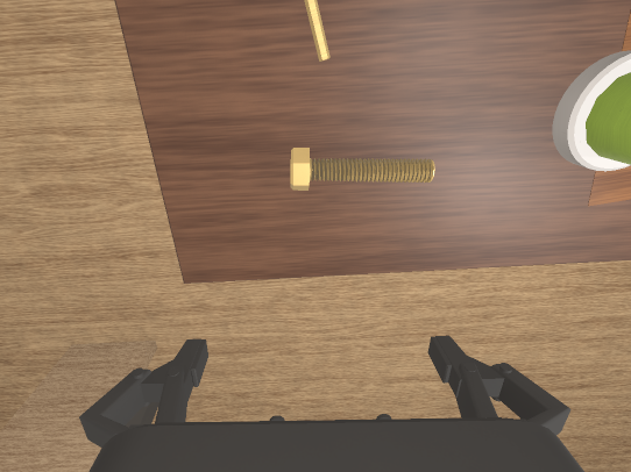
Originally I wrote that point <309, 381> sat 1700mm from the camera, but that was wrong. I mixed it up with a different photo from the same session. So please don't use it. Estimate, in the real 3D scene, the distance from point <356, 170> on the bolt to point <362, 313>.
around 1065mm
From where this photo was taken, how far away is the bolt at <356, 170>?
around 277mm
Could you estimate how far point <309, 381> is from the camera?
around 1418mm
